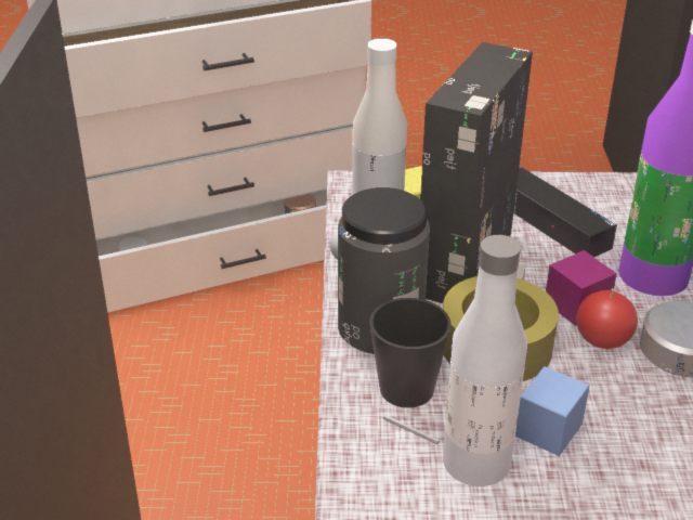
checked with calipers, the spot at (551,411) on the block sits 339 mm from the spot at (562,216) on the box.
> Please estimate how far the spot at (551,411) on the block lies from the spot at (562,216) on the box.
339 mm
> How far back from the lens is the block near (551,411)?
900 mm
